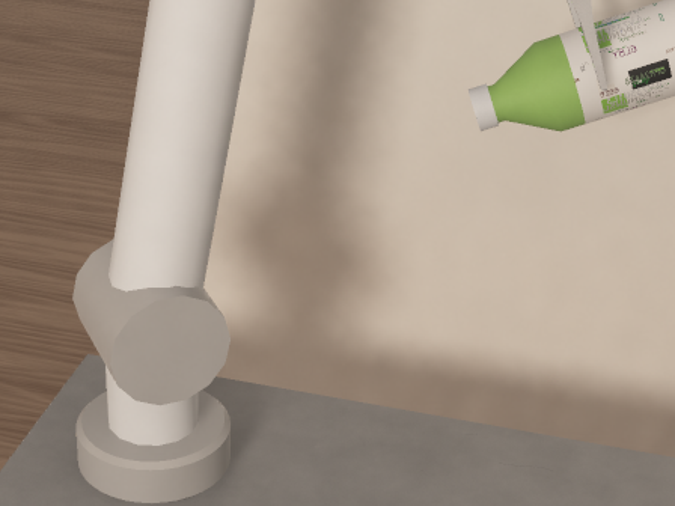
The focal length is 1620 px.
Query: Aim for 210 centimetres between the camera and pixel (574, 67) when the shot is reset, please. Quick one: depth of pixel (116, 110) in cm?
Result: about 334.5 centimetres
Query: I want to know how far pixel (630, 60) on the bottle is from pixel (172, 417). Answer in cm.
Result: about 38.1 centimetres
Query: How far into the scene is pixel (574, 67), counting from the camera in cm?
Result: about 108.3 centimetres
